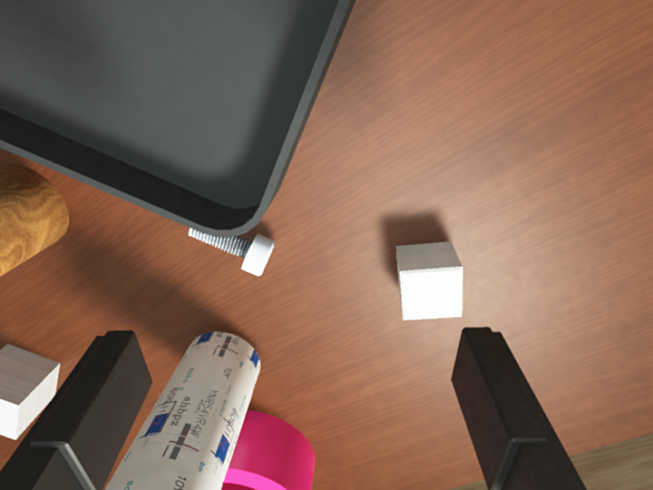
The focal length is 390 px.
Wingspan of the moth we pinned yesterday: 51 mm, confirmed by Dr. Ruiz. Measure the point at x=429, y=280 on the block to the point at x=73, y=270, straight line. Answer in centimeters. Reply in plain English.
I get 23.2 centimeters.
